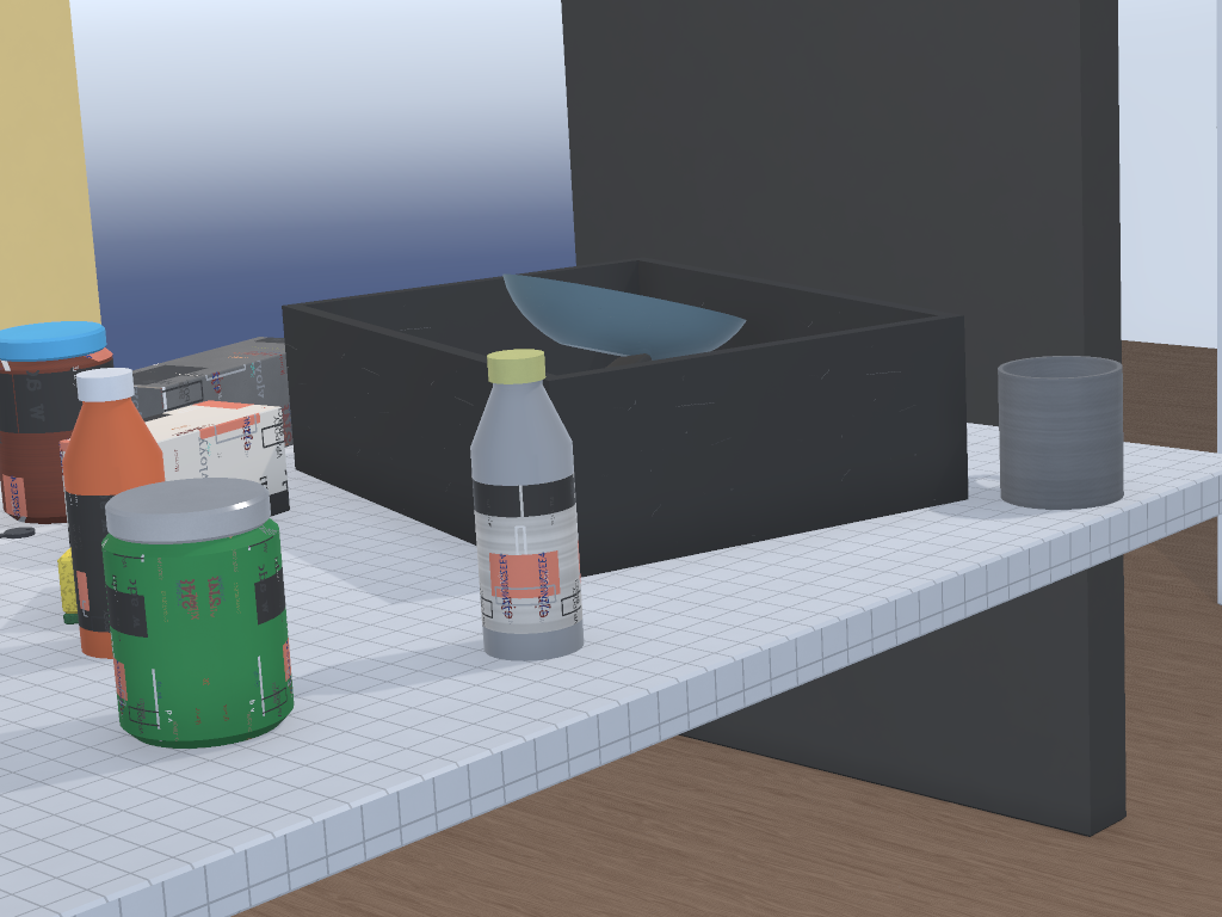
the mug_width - 8 cm.
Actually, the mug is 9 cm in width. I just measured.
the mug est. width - 9 cm.
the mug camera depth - 184 cm.
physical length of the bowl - 17 cm.
